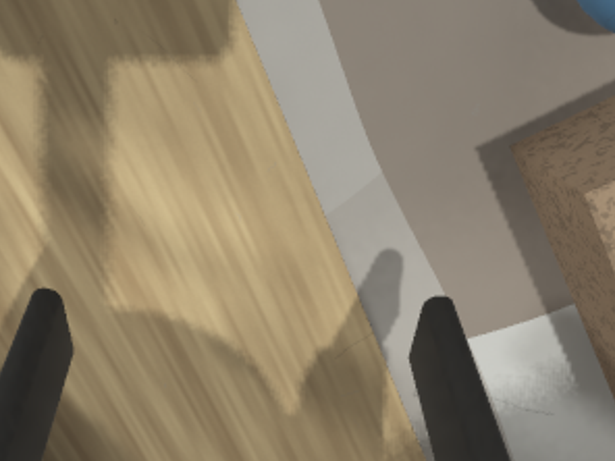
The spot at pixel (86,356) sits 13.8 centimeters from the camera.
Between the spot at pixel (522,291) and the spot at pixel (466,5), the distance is 5.9 centimeters.
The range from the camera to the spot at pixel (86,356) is 13.8 centimeters.
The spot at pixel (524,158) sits 11.9 centimeters from the camera.
